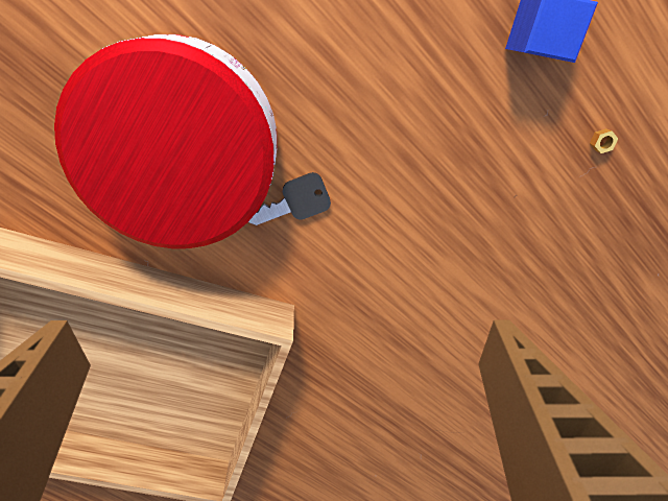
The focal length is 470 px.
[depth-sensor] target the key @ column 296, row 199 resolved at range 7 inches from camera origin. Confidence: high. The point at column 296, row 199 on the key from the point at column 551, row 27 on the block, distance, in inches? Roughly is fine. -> I get 4 inches.
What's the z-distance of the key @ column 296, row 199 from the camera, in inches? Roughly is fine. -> You said it's 7 inches.
